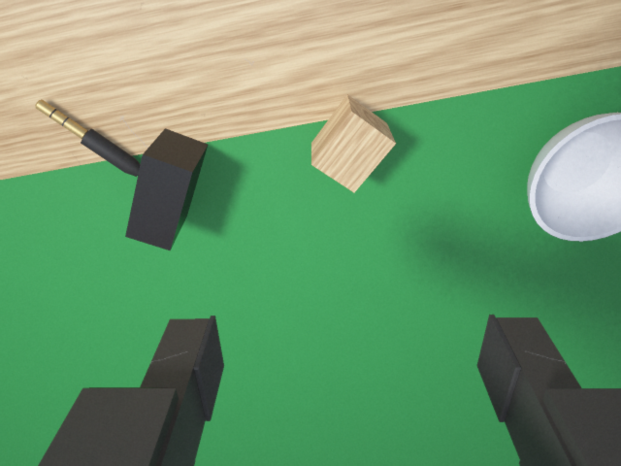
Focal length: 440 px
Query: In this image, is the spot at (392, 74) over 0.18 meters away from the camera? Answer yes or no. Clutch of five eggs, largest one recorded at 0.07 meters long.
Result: Yes.
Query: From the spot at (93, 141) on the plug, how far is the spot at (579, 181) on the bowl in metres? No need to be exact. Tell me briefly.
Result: Approximately 0.3 meters.
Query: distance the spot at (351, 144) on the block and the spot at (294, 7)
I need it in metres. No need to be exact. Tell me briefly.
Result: I'd say 0.08 meters.
